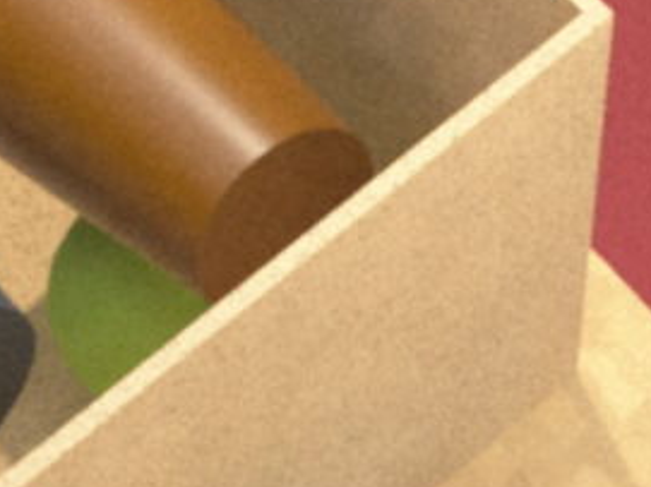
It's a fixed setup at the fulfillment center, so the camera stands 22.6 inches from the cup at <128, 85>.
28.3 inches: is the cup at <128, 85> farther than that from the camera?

No.

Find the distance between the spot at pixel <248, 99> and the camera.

About 22.3 inches.

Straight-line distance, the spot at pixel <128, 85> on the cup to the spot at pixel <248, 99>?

About 0.9 inches.

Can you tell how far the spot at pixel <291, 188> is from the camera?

About 22.4 inches.

